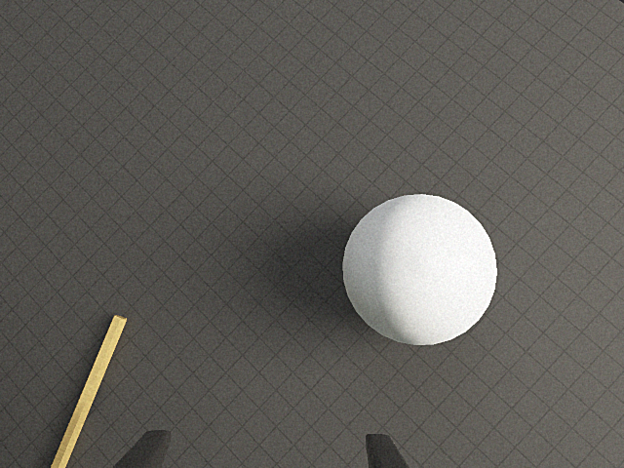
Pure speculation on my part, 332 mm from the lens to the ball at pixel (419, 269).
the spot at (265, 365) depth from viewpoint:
239 mm
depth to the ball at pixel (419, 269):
178 mm
